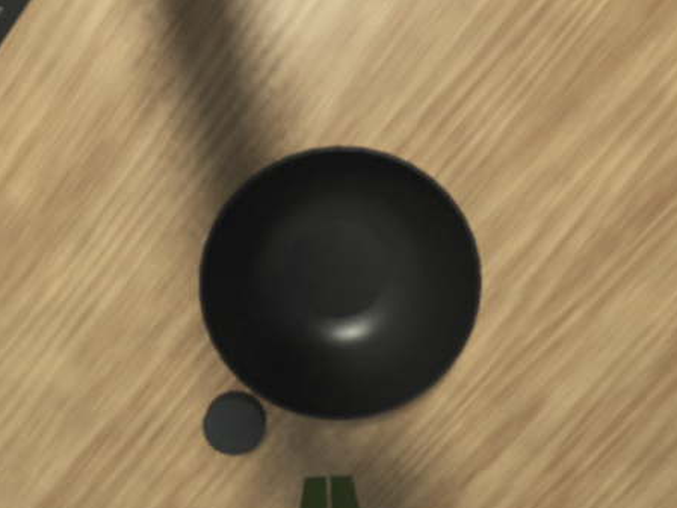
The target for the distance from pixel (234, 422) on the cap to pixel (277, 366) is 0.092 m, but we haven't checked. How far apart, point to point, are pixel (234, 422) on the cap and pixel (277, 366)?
It's about 0.068 m.
